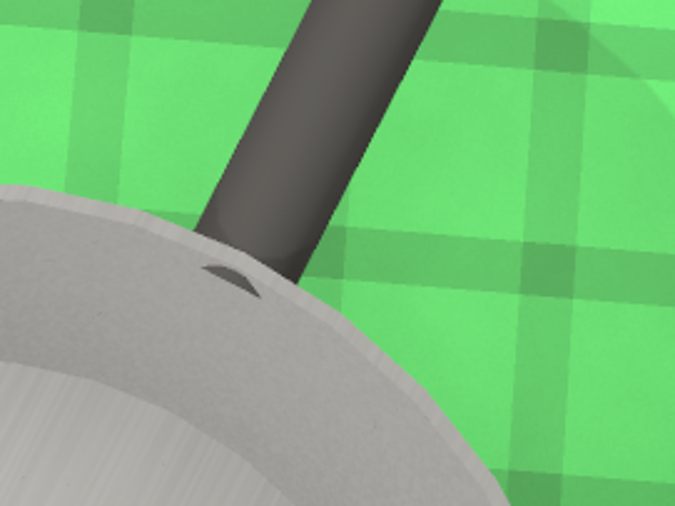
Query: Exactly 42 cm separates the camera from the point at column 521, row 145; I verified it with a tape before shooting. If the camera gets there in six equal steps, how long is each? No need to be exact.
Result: 7 cm
